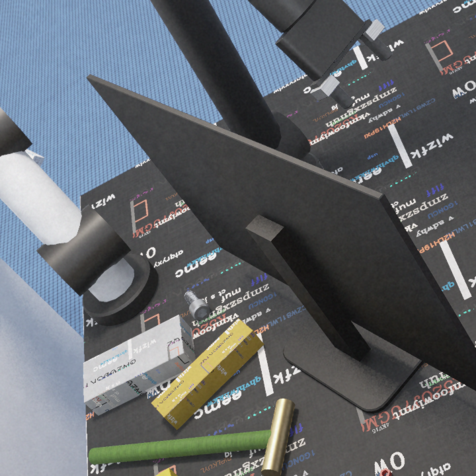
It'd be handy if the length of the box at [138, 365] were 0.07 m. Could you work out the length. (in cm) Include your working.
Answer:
Depth ≈ 160.9 cm
Endpoints: (84, 392), (193, 338)
Size in pixels = √((193 - 84)² + (392 - 338)²) = 122 px
Focal length ≈ 1020 px
Physical size = depth · size in pixels / focal length = 160.9 · 122 / 1020 = 19.2 cm
